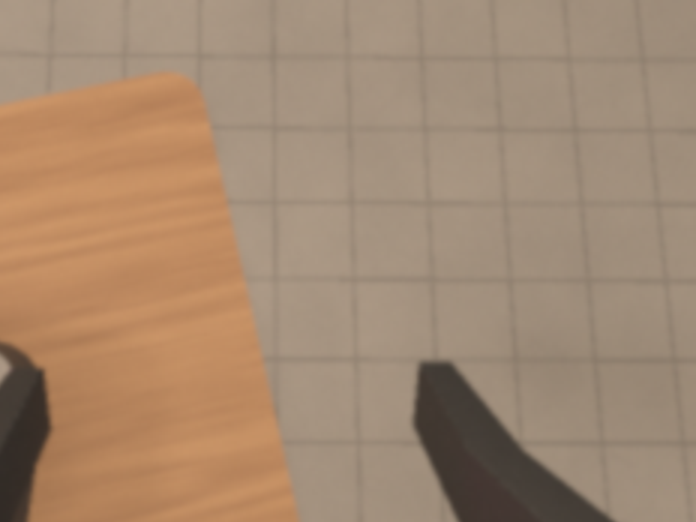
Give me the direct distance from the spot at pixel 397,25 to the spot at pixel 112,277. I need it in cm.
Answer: About 11 cm.
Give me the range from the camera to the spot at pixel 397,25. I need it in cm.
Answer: The camera is 18.5 cm from the spot at pixel 397,25.
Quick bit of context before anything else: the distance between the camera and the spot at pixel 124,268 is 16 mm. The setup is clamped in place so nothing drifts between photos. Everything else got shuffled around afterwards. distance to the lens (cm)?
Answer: 16 mm can't be right. It looks like about 16 cm.
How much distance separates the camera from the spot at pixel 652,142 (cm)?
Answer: Close to 19.6 cm.
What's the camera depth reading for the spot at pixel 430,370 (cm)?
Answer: Around 11.1 cm.
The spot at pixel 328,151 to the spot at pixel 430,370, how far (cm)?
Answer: 8.5 cm or so.
